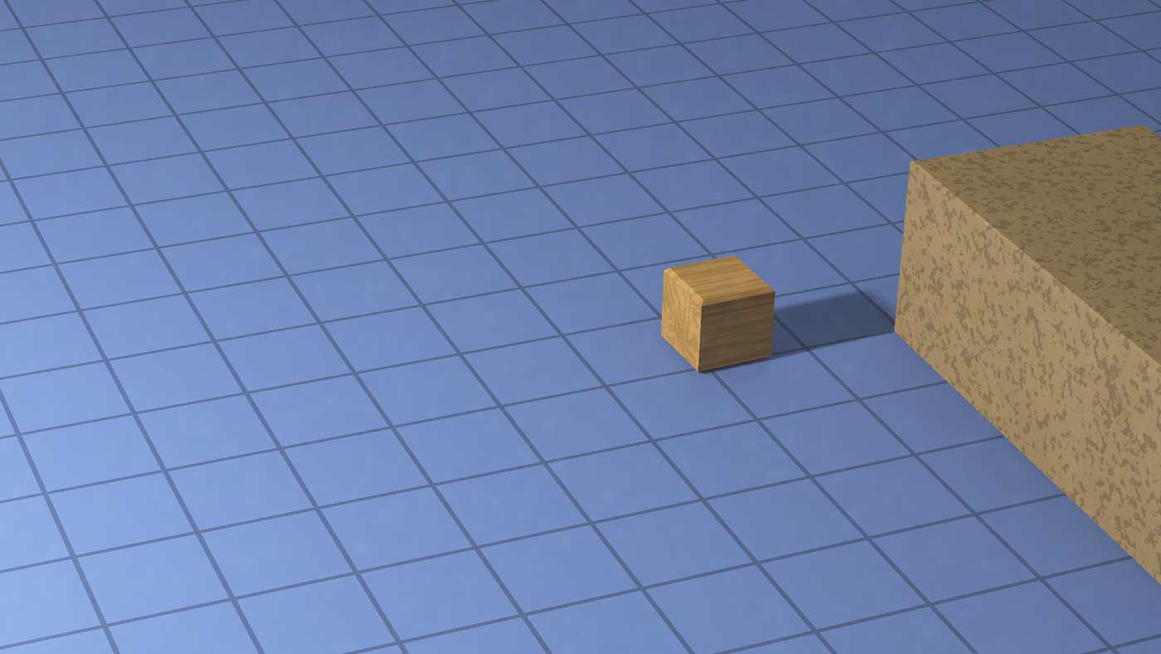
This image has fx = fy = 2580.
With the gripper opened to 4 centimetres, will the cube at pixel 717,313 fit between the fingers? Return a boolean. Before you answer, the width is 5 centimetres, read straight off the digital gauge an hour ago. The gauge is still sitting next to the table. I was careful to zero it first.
False
